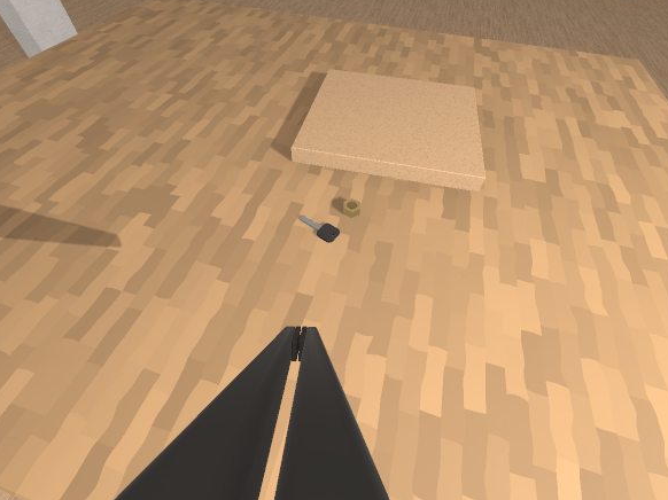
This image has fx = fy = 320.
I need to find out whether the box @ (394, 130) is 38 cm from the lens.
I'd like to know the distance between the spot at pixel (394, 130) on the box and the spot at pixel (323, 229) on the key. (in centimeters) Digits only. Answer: 19.3
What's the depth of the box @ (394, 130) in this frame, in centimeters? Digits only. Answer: 43.8
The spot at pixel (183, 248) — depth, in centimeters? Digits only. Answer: 33.3
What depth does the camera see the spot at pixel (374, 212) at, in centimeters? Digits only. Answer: 37.6
